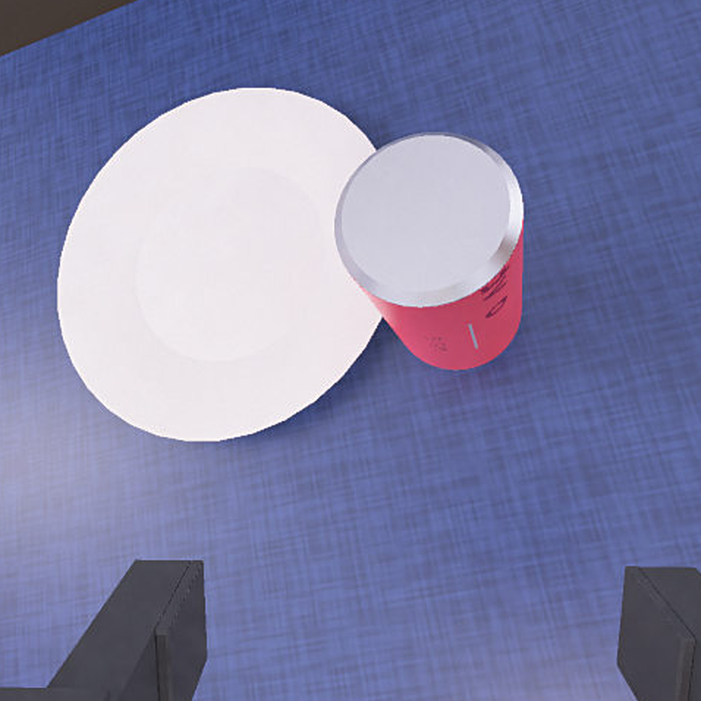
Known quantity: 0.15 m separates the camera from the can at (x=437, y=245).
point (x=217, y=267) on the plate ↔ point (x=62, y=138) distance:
0.134 m
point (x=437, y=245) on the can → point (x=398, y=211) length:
0.015 m
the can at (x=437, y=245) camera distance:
0.15 m
